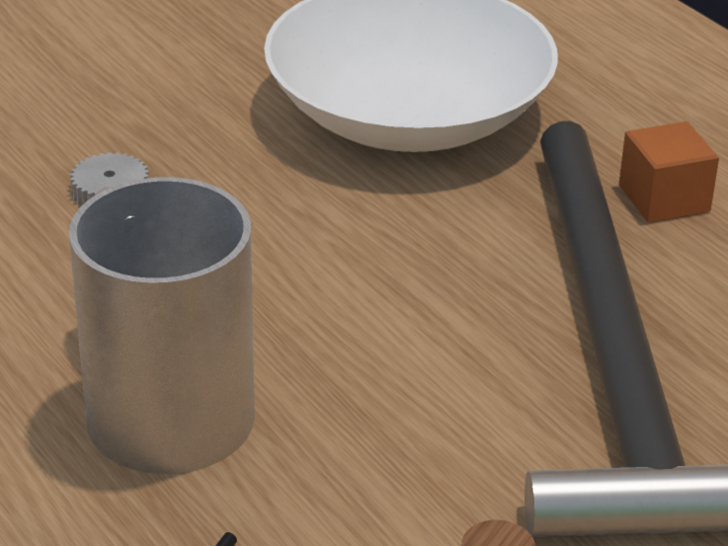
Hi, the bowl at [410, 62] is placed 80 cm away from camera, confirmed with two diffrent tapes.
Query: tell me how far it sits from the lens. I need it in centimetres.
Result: 80 cm
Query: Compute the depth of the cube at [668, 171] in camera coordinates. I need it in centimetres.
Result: 70 cm
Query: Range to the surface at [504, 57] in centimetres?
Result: 78.5 cm
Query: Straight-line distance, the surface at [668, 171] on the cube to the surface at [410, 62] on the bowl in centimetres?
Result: 14.8 cm
